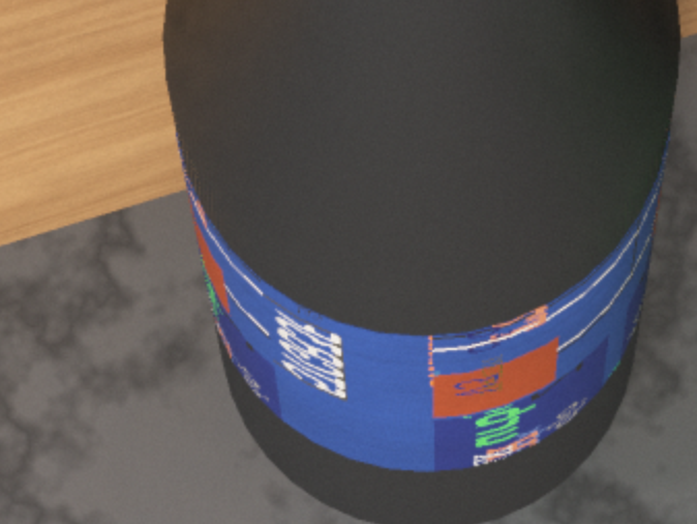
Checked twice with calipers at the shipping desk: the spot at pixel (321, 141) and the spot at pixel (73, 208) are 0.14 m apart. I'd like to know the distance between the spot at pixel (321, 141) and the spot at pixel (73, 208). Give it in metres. The answer is 0.14 m.
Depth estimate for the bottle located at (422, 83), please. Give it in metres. 0.439 m from the camera.
